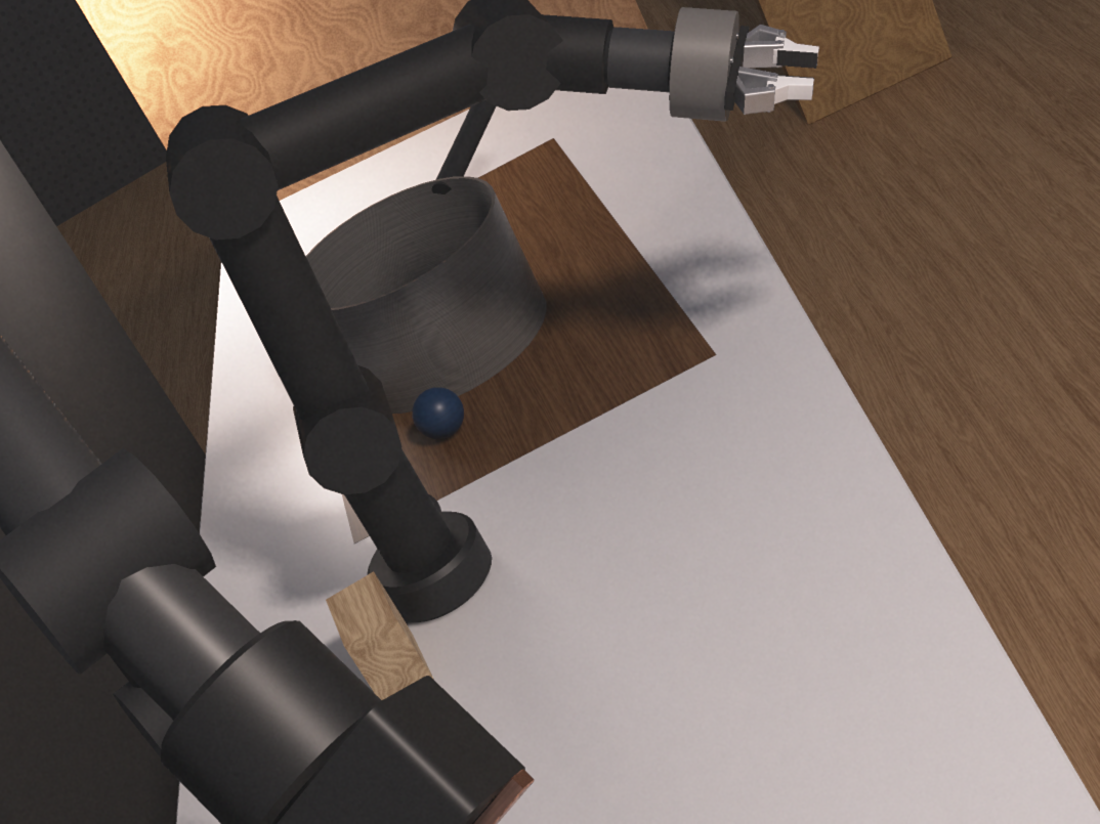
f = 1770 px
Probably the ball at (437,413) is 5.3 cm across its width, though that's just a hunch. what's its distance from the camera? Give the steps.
Physical size ≈ 4.1 cm
Endpoints: (413, 413), (463, 413)
Size in pixels = 463 - 413 = 50 px
Depth = focal length * physical size / size in pixels = 1770 * 4.1 / 50 = 145.1 cm
